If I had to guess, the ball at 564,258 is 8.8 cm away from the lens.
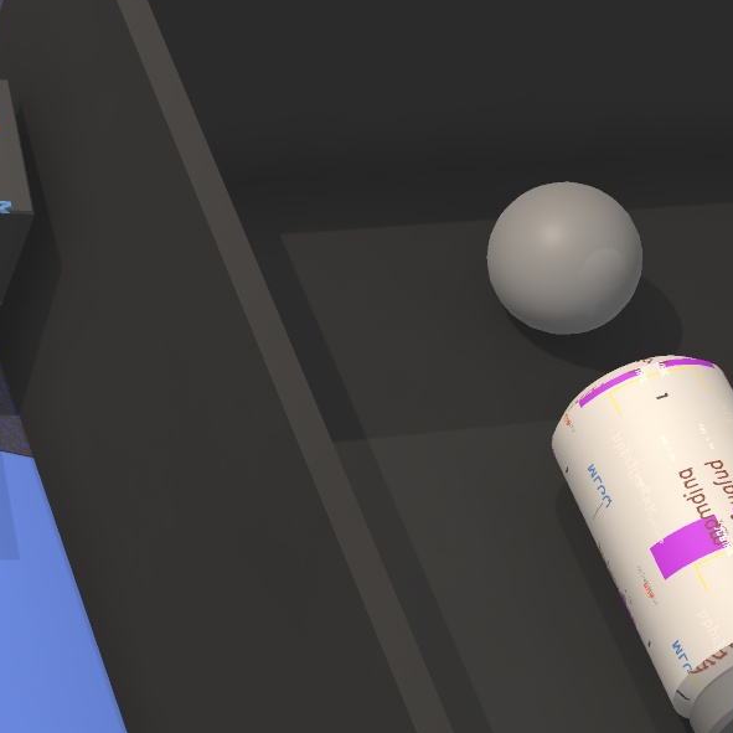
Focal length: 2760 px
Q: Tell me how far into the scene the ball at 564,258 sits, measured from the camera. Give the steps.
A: Actual size ≈ 5.5 cm
Edge pixels: (488, 258), (641, 258)
Size in the image = 641 - 488 = 153 px
Depth = focal length × actual size / size in the image = 2760 × 5.5 / 153 = 99.2 cm
